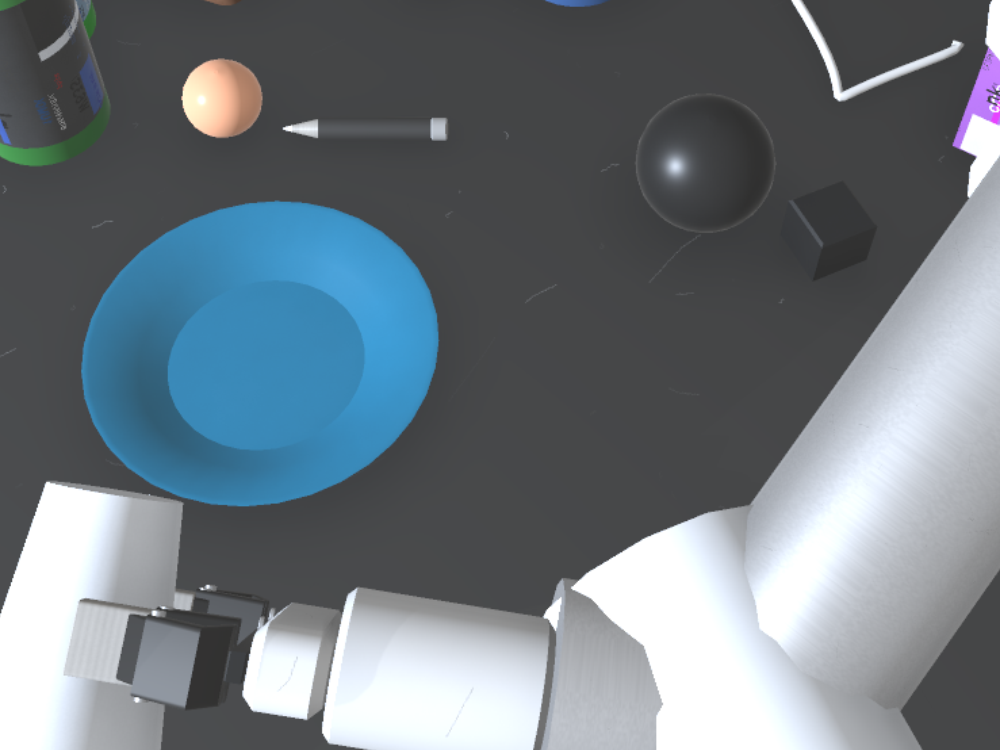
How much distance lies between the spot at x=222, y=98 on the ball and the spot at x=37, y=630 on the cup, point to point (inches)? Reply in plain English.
14 inches or so.
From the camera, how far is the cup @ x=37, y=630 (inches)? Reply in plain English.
19.7 inches or so.
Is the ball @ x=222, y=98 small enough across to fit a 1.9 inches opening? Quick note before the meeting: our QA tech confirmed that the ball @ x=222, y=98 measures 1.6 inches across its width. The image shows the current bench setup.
Yes
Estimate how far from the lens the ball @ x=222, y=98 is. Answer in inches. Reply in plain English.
Depth: 30.8 inches.
